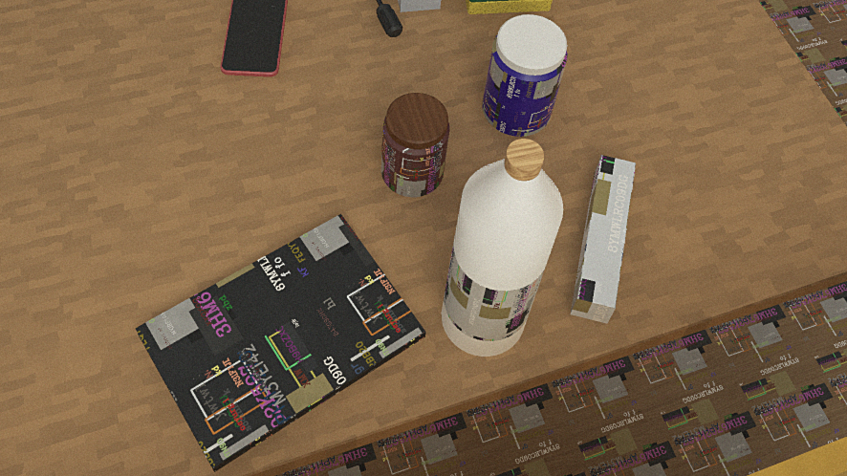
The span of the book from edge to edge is 16.5 centimeters.
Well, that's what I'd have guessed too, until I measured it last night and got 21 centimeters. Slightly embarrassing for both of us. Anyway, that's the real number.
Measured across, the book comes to 21 centimeters.
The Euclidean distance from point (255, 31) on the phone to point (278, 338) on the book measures 51.7 centimeters.
